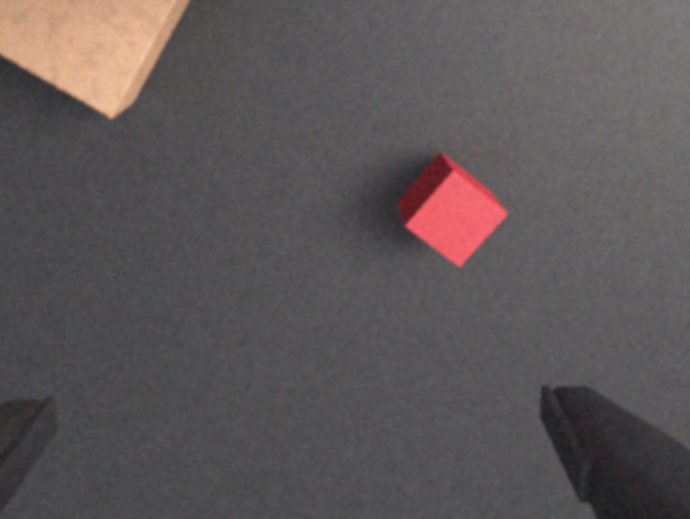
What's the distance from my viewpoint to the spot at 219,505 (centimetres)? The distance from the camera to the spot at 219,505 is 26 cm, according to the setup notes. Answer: 26 cm
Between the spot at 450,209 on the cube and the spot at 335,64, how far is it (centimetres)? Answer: 5 cm
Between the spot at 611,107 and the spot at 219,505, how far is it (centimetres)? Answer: 20 cm
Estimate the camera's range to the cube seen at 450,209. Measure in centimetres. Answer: 19 cm
